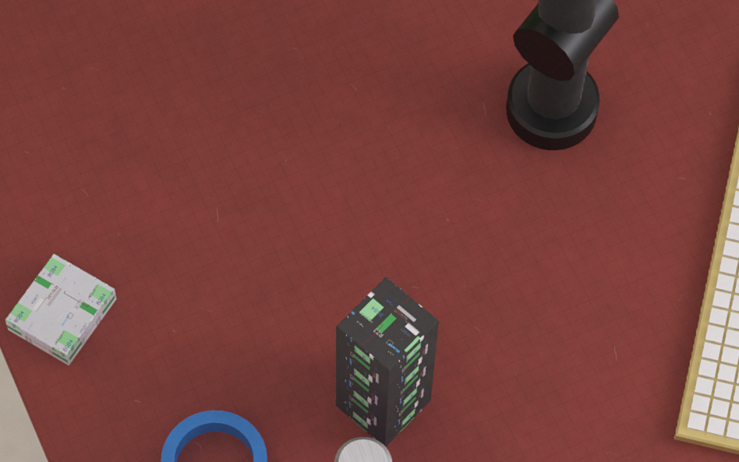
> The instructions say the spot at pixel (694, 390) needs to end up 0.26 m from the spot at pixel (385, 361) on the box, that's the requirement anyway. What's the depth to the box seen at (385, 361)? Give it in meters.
2.18 m.
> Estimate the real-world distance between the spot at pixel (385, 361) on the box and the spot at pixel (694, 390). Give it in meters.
0.36 m.
